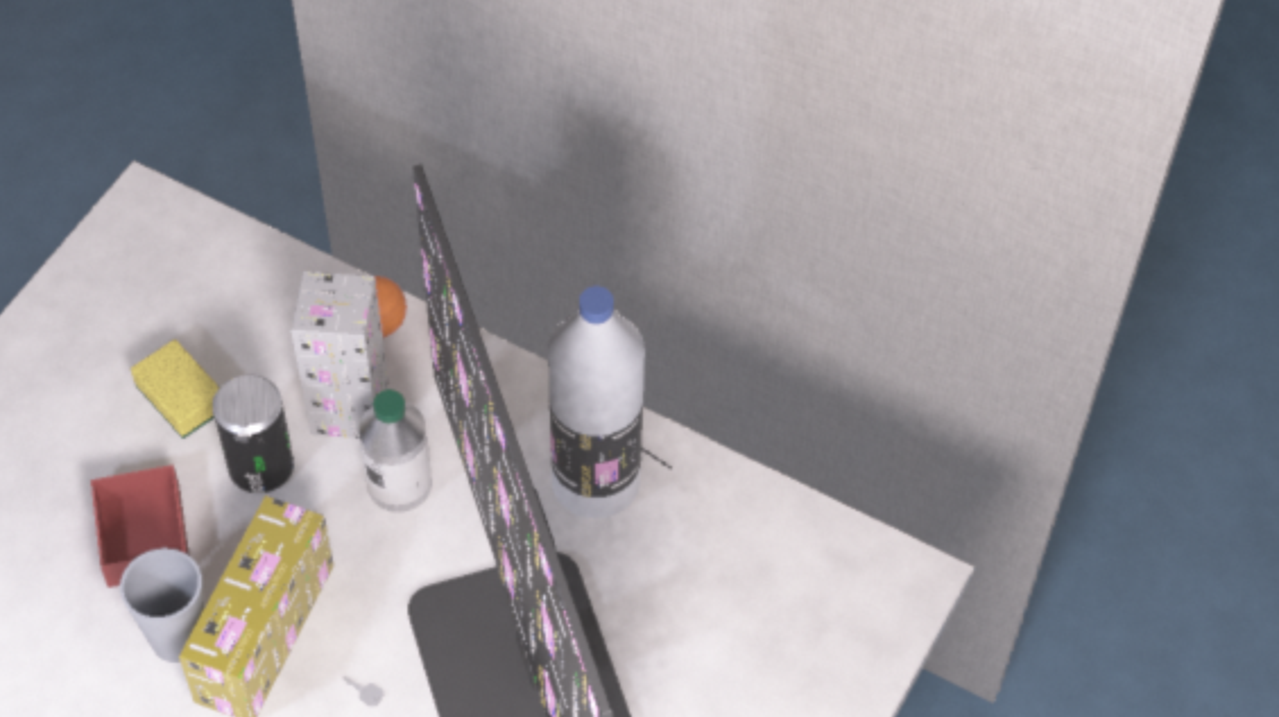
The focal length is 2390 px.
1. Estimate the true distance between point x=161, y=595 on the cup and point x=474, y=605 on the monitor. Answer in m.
0.29
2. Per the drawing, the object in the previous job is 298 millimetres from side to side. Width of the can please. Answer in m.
0.06
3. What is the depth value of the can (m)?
2.25
